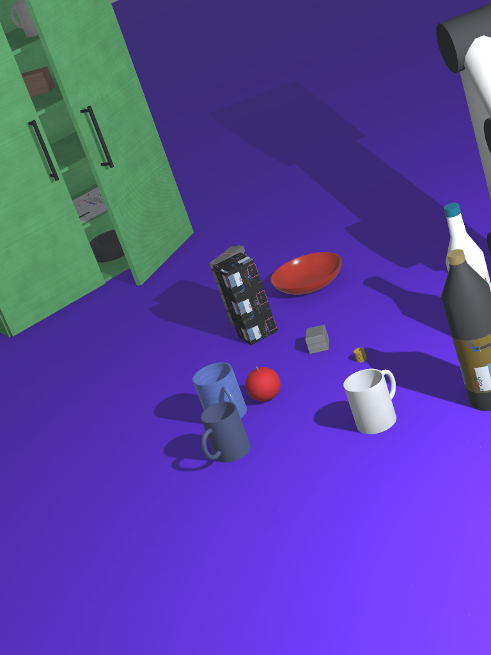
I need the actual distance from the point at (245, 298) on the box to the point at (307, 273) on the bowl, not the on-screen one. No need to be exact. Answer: 0.3 meters
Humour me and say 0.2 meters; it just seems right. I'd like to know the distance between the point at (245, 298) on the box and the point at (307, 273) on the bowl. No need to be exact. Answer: 0.3 meters
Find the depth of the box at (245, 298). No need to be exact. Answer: 2.8 meters
